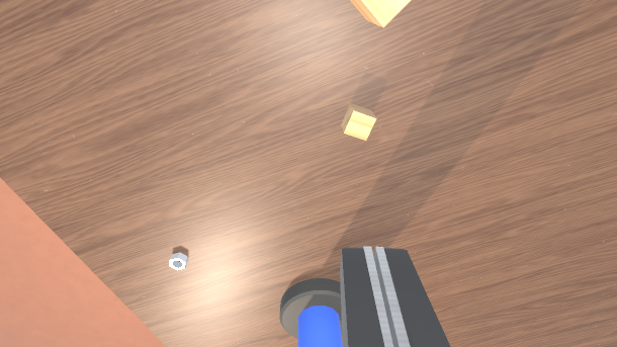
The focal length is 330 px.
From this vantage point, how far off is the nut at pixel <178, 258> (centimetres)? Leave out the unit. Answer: 34.2
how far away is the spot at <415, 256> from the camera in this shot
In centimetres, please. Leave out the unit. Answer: 36.1
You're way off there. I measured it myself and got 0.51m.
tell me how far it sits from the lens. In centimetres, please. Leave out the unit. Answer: 51
